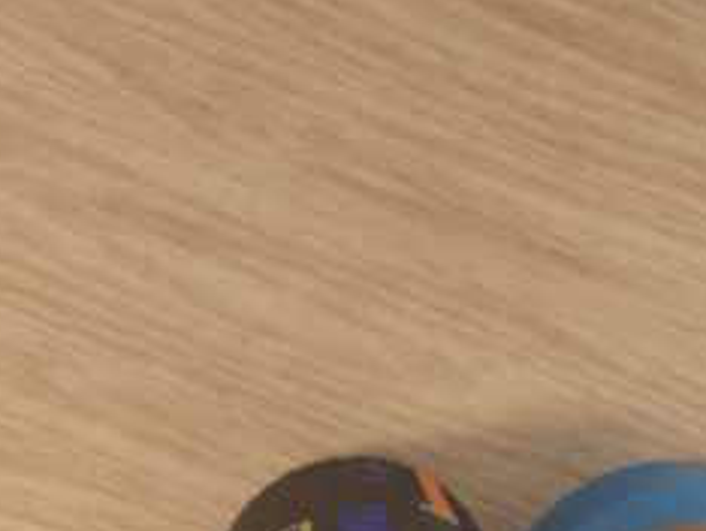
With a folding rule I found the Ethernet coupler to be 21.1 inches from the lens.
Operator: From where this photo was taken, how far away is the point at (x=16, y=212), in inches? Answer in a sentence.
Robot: I'd say 11.1 inches.
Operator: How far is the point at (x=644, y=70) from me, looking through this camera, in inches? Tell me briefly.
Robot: Estimated at 11.4 inches.
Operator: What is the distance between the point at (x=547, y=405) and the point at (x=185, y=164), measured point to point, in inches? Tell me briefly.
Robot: Estimated: 4.4 inches.
